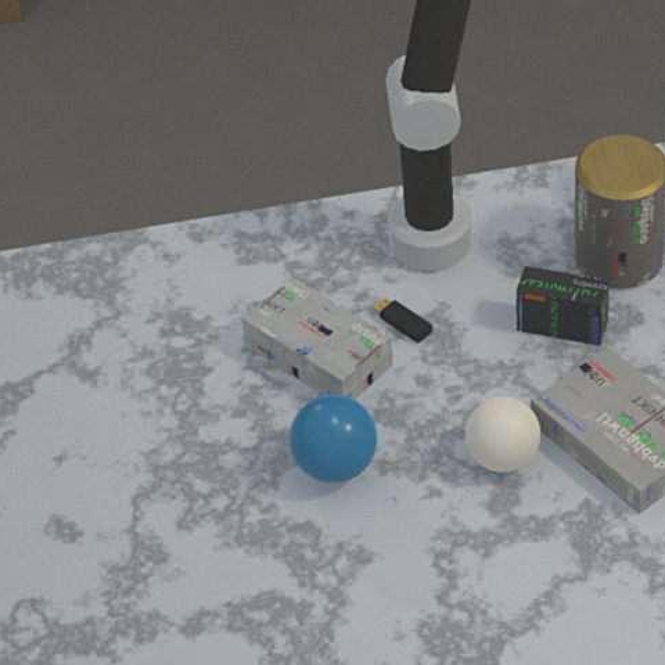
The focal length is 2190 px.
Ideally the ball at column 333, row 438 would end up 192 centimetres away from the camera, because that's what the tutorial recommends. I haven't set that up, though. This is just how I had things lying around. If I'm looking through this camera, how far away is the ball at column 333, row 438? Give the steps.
True size ≈ 6.6 cm
Edges: (288, 439), (377, 439)
Size in the image = 377 − 288 = 89 px
Distance from the camera = focal length × true size / size in the image = 2190 × 6.6 / 89 = 162.4 cm
